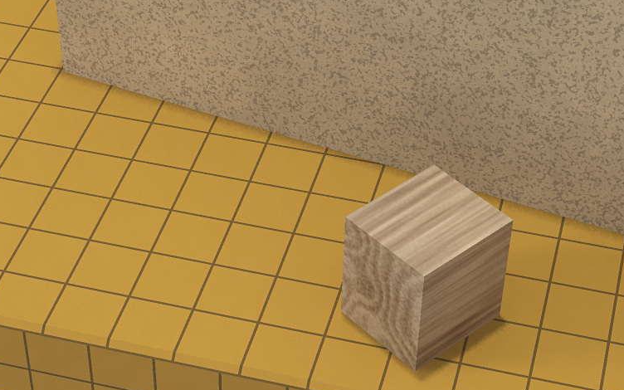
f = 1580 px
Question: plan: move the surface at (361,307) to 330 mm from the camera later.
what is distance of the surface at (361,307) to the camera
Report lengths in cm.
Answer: approximately 38.8 cm

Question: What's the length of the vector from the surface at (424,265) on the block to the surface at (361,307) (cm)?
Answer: approximately 3.1 cm

